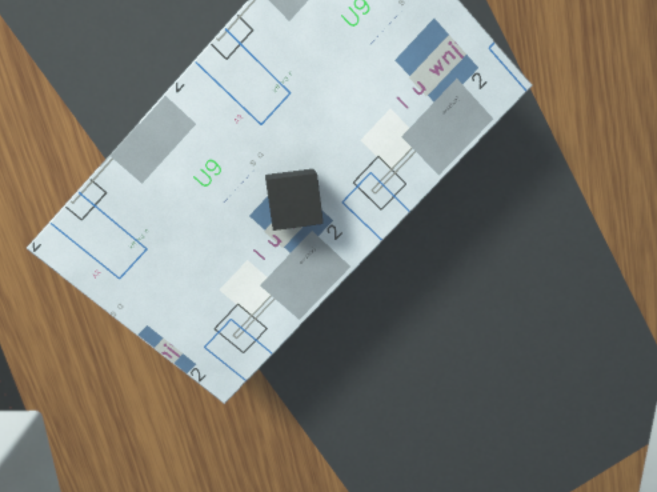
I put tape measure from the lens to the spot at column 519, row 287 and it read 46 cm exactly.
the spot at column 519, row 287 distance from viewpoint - 46 cm
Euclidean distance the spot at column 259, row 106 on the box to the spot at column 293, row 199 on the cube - 5.7 cm
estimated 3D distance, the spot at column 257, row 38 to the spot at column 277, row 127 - 4.7 cm
